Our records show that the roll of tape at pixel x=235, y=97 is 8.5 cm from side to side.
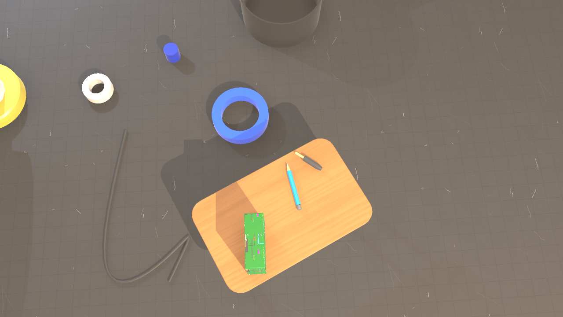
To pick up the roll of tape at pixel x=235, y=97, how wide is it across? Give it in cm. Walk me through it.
Actual size: about 8.5 cm (given)
There's nothing to calculate: the width is 8.5 cm.
